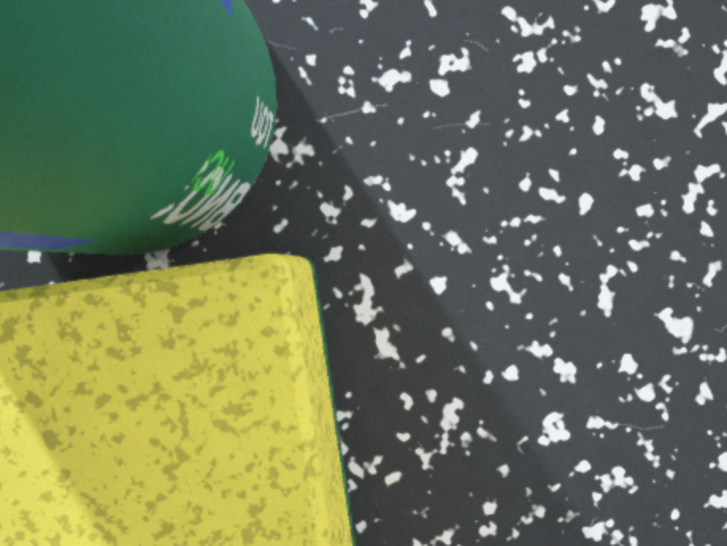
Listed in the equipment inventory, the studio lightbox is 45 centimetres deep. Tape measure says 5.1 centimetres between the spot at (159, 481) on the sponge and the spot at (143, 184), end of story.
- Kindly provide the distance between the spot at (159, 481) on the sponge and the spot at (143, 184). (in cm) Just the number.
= 5.1
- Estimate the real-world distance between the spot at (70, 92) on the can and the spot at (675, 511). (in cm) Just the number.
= 15.1
